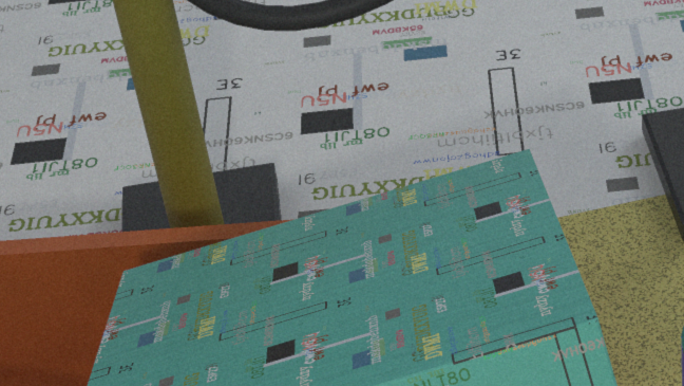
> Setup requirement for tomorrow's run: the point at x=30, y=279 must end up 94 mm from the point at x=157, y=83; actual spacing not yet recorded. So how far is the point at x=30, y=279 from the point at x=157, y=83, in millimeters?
107 mm
